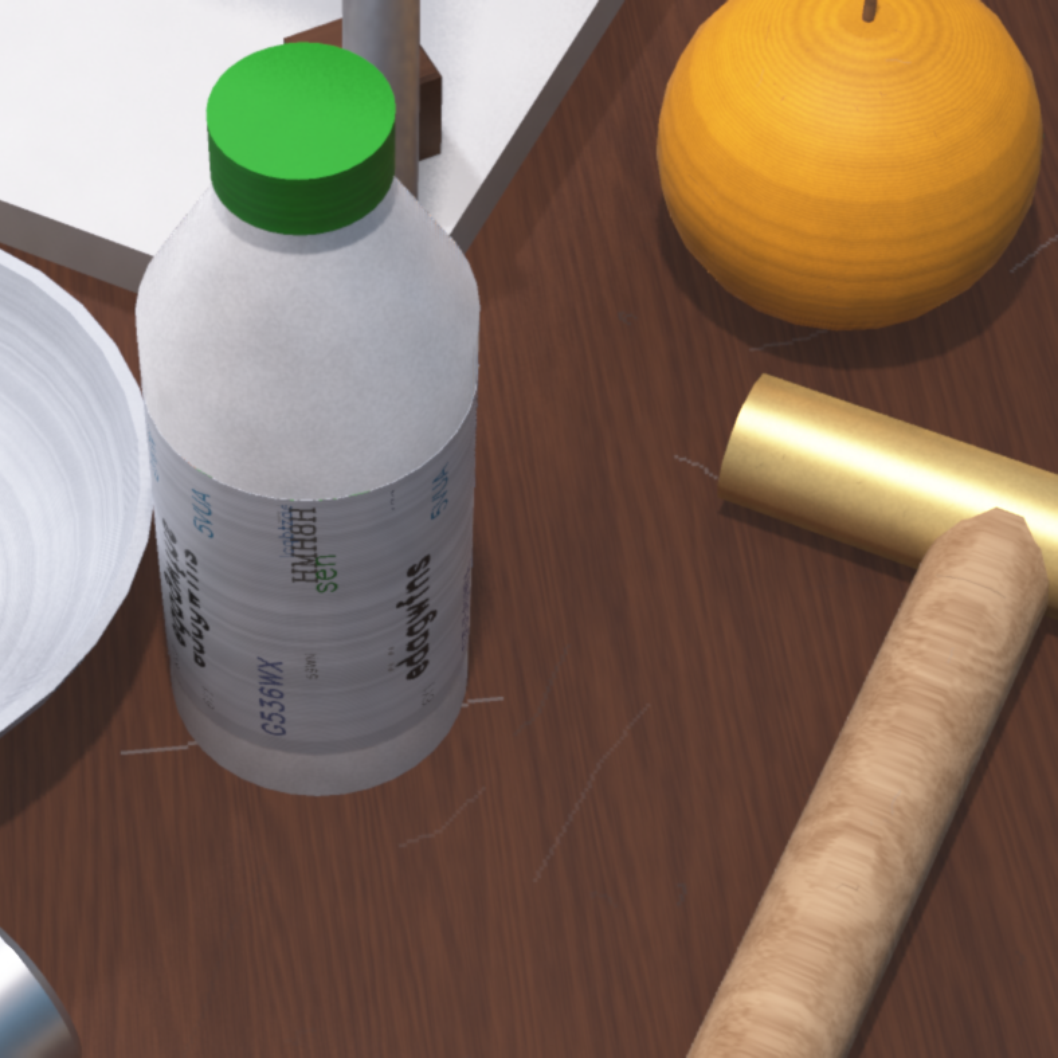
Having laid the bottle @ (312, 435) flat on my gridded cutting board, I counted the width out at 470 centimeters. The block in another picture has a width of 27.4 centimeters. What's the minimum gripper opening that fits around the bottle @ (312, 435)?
I think there's been a mix-up: it looks like 5.7 centimeters, not 470 centimeters.

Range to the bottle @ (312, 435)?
around 52.4 centimeters

